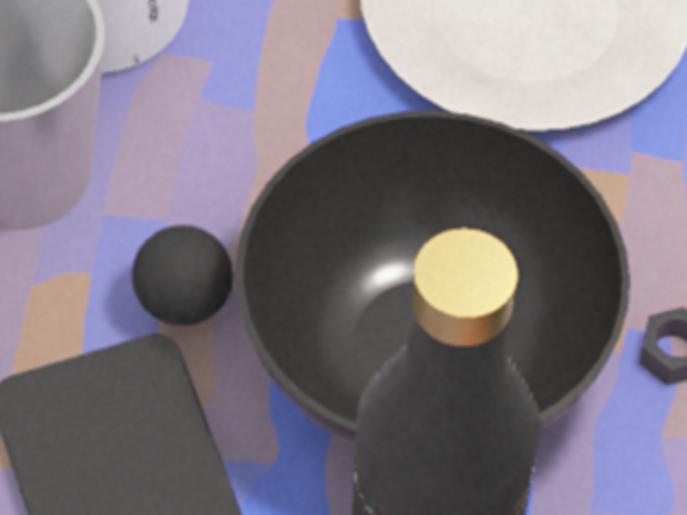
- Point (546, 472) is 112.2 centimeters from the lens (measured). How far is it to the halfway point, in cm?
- That would be 56.1 centimeters.
